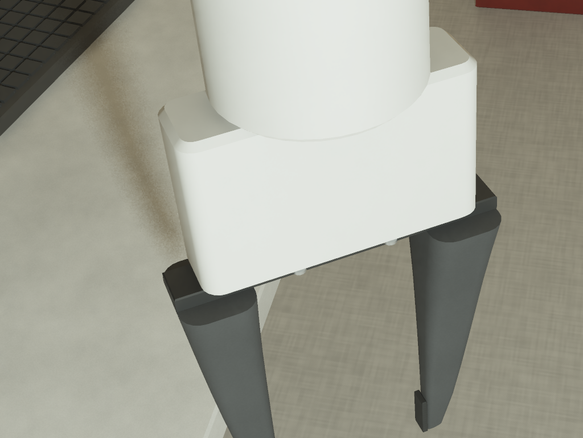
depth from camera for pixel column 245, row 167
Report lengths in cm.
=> 34.6 cm
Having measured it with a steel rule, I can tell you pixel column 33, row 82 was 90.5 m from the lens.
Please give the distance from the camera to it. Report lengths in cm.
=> About 90.5 cm, going by the photo. Is 90.5 m a typo?
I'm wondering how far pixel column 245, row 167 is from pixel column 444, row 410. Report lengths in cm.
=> 17.6 cm
